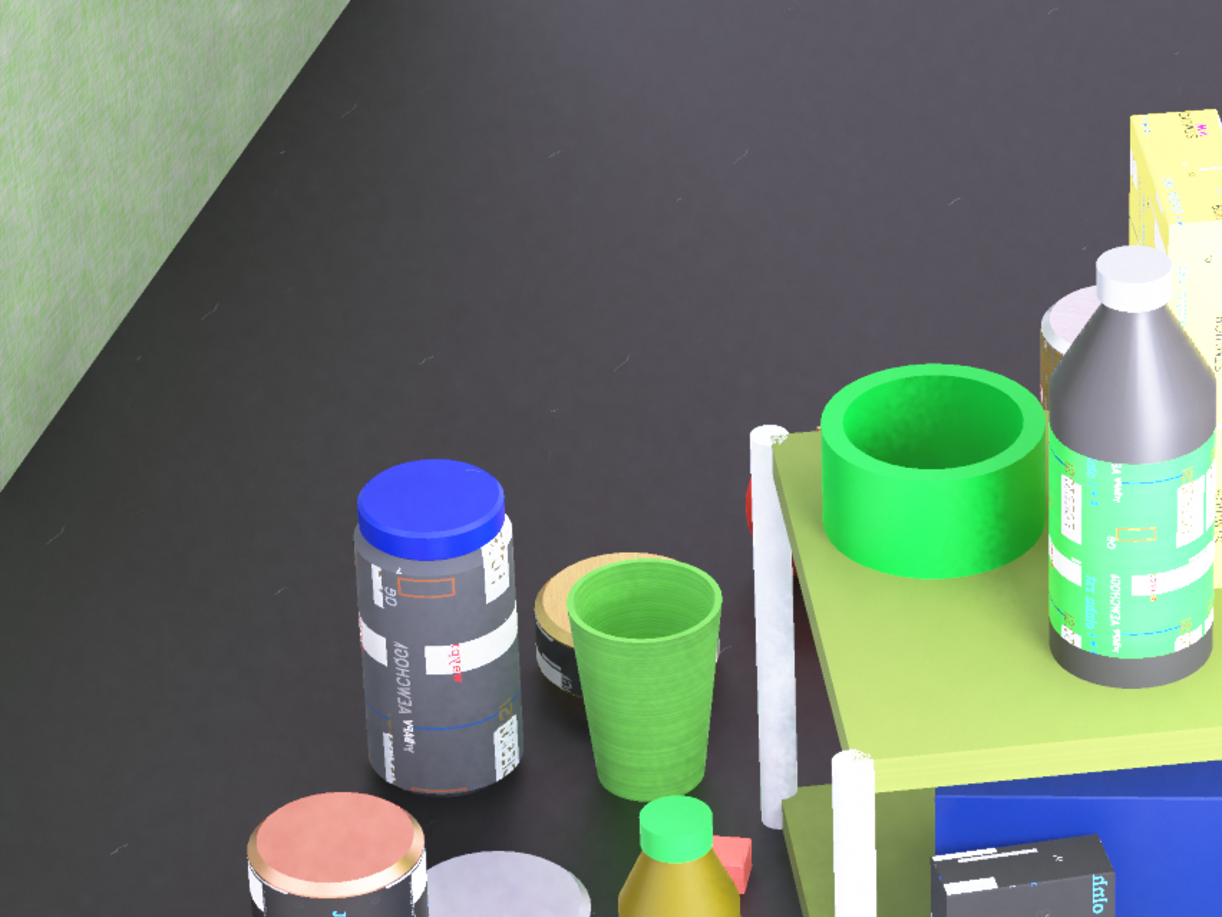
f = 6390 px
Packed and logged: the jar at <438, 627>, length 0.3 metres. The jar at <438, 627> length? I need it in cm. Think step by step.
Actual span = 30.0 cm (given)
So the length is 30.0 cm.
